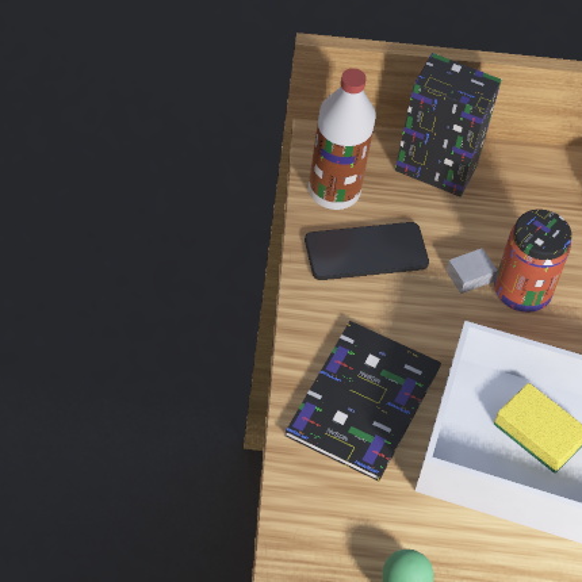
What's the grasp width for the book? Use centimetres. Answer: My estimate is 12 cm.
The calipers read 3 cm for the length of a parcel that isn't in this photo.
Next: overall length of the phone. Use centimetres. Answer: It comes to about 15 cm.
